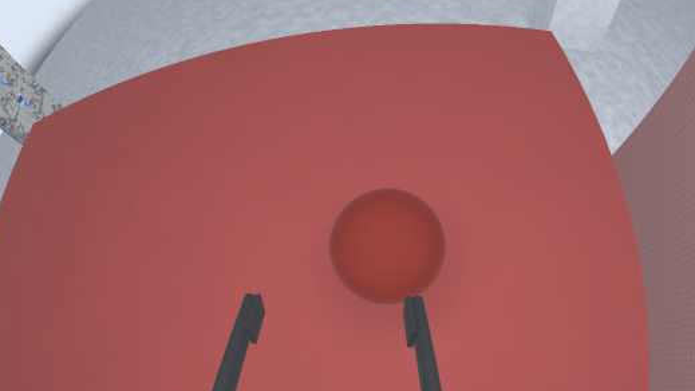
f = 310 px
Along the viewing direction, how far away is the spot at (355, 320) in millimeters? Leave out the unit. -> 202
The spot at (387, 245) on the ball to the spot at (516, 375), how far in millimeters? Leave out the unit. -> 135
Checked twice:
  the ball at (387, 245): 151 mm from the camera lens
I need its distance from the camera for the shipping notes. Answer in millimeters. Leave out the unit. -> 151
